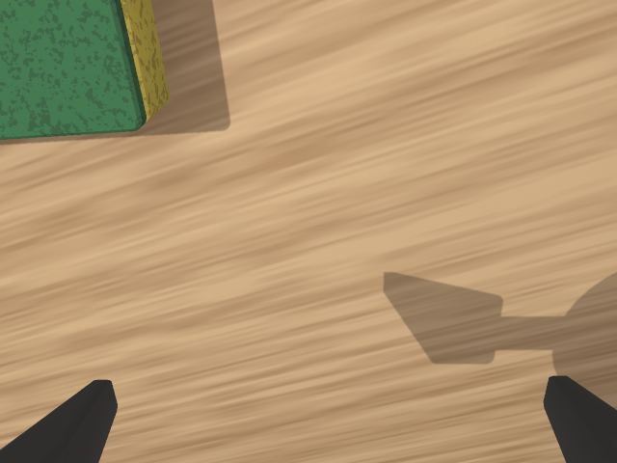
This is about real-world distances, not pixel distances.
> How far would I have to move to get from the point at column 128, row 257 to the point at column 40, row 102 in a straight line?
Approximately 7.5 centimetres.
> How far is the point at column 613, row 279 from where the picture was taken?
Approximately 20.1 centimetres.
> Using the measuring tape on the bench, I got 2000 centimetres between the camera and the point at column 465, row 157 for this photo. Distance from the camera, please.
2000 centimetres can't be right. It looks like about 18 centimetres.
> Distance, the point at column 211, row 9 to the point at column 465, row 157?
Approximately 9.5 centimetres.
